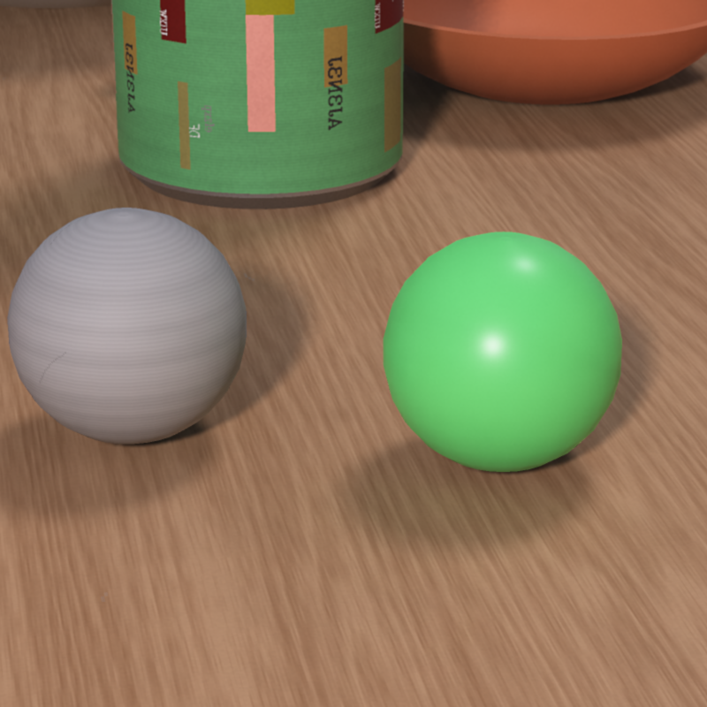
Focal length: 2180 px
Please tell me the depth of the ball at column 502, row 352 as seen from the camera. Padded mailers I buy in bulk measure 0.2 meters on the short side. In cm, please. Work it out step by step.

Physical span ≈ 3.9 cm
Edges: (383, 351), (621, 351)
Apparent span = 621 - 383 = 238 px
Depth = focal length * physical span / apparent span = 2180 * 3.9 / 238 = 35.7 cm
